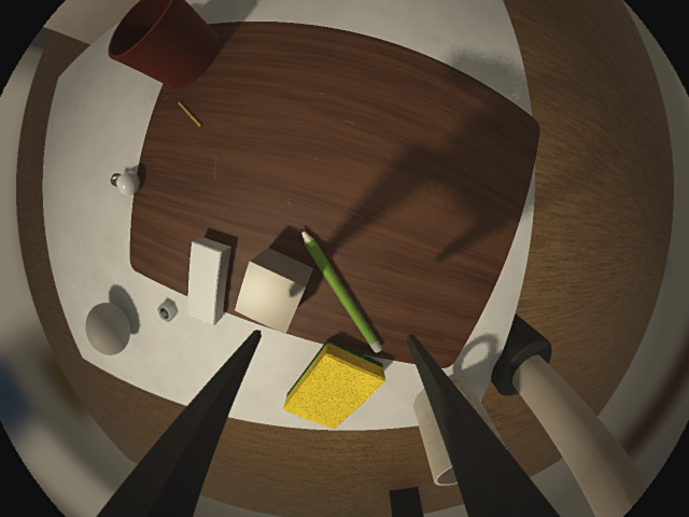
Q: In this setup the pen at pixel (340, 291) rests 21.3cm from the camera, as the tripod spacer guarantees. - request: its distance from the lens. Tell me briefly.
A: From what you told me, 21.3cm.
